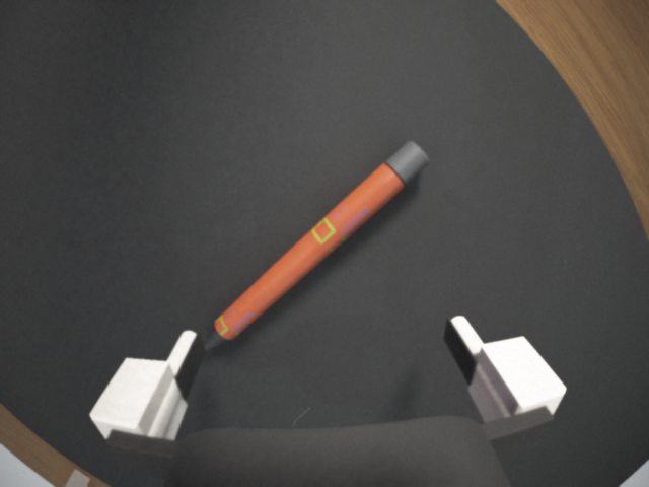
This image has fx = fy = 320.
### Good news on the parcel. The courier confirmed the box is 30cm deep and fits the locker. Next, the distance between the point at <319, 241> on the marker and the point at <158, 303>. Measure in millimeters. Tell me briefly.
Somewhere around 95 millimetres.

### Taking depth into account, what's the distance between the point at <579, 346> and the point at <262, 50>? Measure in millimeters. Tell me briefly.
approx 269 millimetres

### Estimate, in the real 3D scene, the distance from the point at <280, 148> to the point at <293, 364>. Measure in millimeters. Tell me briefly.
approx 112 millimetres

